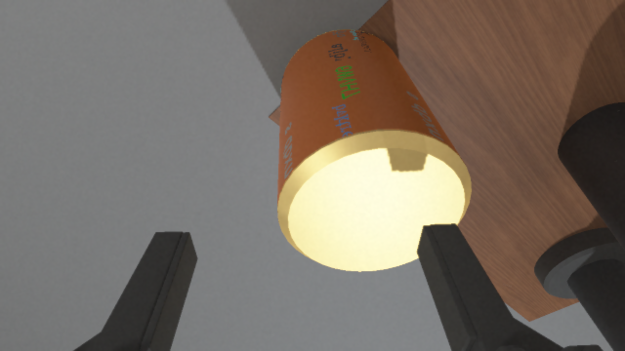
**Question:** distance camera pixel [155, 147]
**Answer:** It's 23.7 centimetres away.

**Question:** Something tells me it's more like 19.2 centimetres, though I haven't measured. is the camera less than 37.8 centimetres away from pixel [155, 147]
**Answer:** Yes.

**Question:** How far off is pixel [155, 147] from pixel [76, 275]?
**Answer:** Somewhere around 17.9 centimetres.

